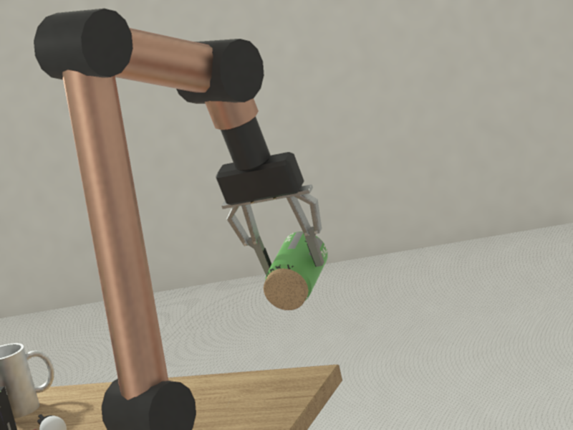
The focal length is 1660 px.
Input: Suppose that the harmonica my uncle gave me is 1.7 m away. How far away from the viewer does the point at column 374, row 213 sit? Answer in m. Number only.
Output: 5.92
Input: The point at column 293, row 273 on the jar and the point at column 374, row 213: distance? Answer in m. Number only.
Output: 3.68
